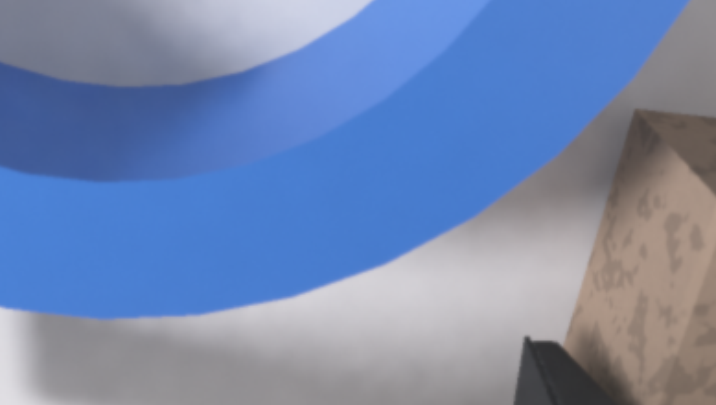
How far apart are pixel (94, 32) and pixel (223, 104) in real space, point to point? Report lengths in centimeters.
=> Taking depth into account, pixel (94, 32) and pixel (223, 104) are 1.7 cm apart.
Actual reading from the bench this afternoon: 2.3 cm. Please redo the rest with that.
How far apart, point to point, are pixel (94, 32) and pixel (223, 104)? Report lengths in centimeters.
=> Measured point to point, pixel (94, 32) and pixel (223, 104) are 2.3 cm apart.
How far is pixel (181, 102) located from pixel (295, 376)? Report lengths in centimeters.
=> The direct distance between pixel (181, 102) and pixel (295, 376) works out to 5.6 cm.
